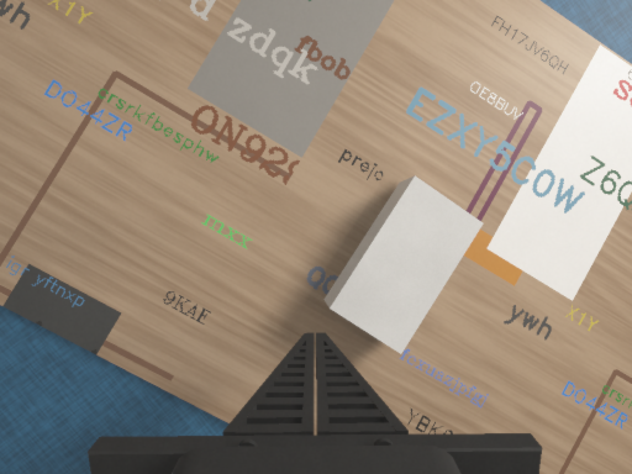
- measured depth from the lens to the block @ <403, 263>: 193mm.
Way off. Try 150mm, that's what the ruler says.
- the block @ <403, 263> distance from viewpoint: 150mm.
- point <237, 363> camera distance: 163mm.
